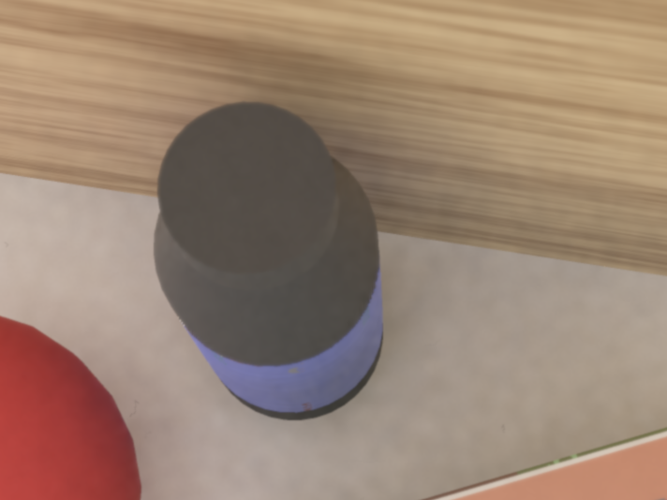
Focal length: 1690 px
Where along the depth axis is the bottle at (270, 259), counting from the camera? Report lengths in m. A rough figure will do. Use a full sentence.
In camera coordinates, the bottle at (270, 259) has a depth of 0.28 metres.
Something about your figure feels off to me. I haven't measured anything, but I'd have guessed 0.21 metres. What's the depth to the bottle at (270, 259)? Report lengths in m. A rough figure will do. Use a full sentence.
The distance between the lens and the bottle at (270, 259) is 0.28 metres.
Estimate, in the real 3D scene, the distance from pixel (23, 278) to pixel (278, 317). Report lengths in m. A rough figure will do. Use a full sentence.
The Euclidean distance from pixel (23, 278) to pixel (278, 317) measures 0.13 metres.
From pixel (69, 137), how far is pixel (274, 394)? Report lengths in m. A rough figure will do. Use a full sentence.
The straight-line distance between pixel (69, 137) and pixel (274, 394) is 0.07 metres.
